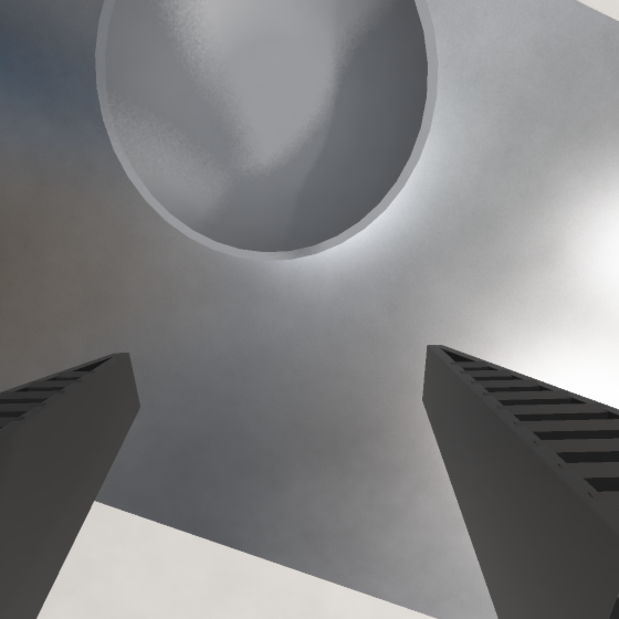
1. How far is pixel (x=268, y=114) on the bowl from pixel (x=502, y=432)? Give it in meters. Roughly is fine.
0.13 metres
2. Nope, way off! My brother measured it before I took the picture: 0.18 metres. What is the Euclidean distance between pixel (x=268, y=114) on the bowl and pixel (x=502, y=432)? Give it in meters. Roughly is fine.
0.18 metres
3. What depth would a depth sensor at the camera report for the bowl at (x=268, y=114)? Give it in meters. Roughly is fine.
0.2 metres
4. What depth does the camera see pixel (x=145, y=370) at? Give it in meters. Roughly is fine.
0.26 metres
